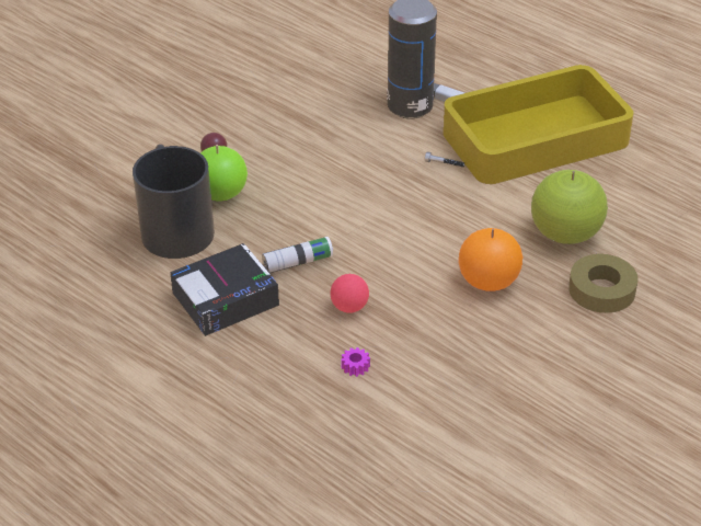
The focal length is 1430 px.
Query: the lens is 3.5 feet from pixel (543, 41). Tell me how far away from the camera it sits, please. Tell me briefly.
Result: The camera sees pixel (543, 41) at a depth of 3.5 feet.
